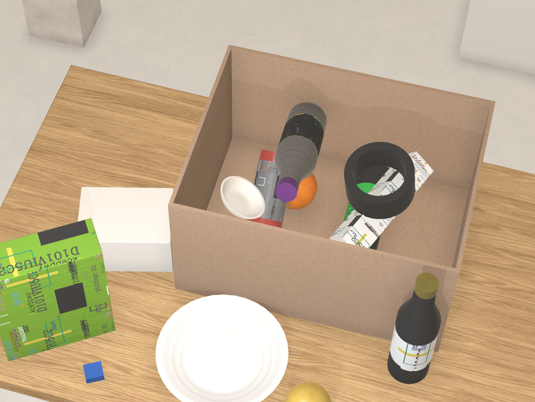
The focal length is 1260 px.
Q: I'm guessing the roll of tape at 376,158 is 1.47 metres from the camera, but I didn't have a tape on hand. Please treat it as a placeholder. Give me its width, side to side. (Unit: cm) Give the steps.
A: Distance from the camera ≈ 178.5 cm
Endpoints: (344, 180), (414, 180)
Apparent size = 414 - 344 = 70 px
Real size = distance from the camera * apparent size / focal length = 178.5 * 70 / 1260 = 9.9 cm
